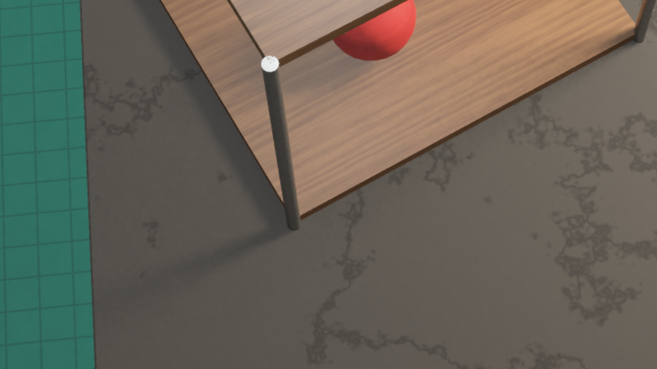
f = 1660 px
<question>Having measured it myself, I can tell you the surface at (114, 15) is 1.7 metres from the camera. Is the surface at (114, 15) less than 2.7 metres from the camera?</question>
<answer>Yes.</answer>
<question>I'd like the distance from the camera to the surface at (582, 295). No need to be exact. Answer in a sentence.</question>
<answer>The z-distance from the camera to the surface at (582, 295) is 1.6 metres.</answer>
